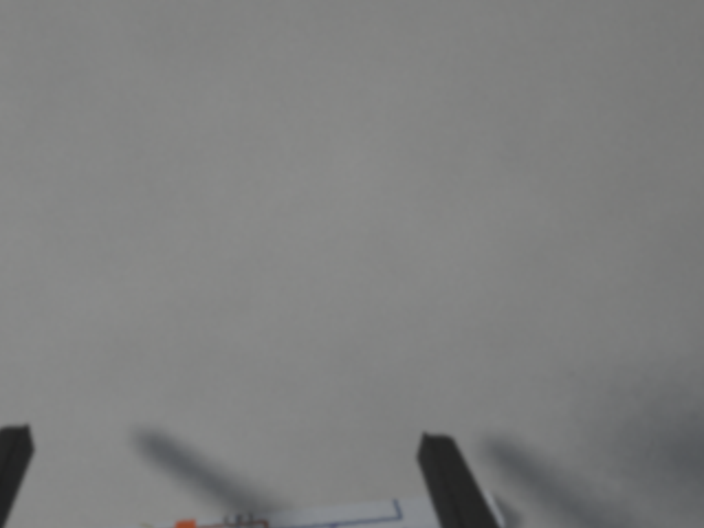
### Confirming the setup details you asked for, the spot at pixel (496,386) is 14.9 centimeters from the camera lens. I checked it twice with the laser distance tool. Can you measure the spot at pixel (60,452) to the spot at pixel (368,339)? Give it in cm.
roughly 7.9 centimeters

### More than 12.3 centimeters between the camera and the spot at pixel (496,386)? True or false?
true

